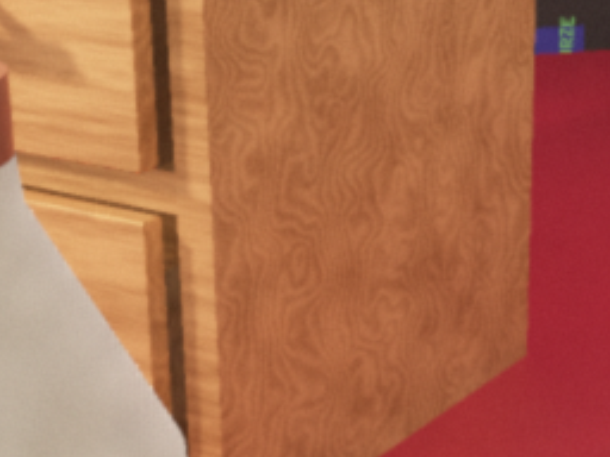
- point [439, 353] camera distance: 92.2 cm.
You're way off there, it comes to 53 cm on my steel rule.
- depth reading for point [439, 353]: 53 cm.
